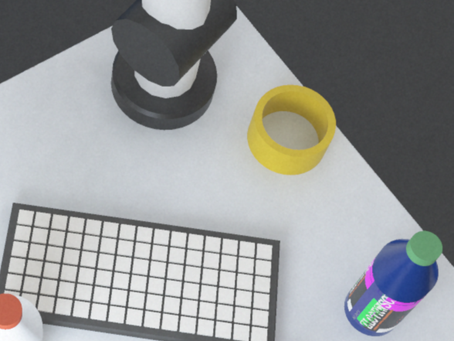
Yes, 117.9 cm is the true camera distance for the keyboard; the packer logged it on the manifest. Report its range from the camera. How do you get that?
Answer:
Distance = 117.9 cm (given)
Answer: 117.9 cm
